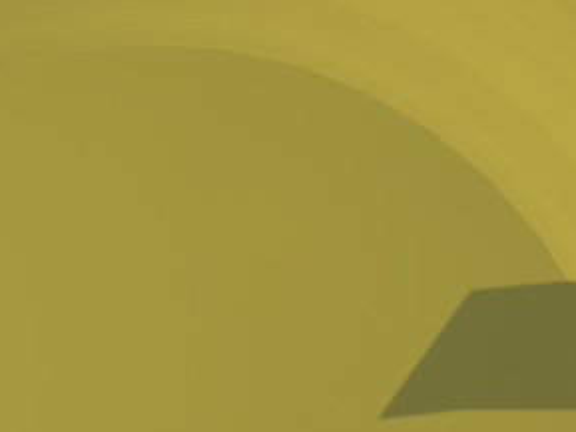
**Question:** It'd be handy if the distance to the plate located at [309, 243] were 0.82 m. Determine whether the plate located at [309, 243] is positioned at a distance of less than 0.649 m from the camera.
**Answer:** Yes.

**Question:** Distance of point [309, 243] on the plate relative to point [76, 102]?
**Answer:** About 0.038 m.

